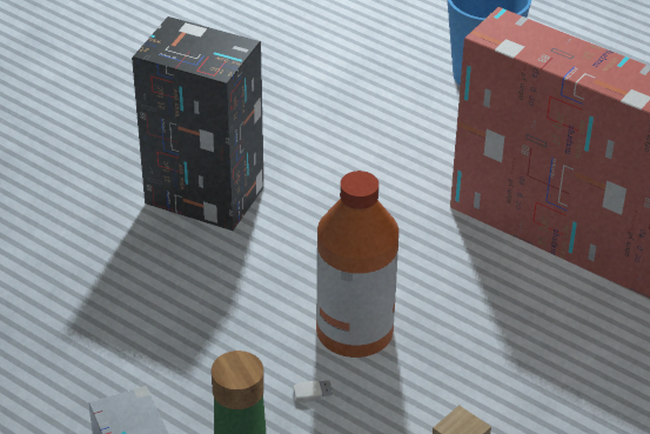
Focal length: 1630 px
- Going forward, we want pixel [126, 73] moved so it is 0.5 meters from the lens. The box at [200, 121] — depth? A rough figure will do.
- Roughly 1.4 meters.
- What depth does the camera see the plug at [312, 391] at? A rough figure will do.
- About 1.3 meters.
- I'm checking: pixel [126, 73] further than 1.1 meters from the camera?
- Yes
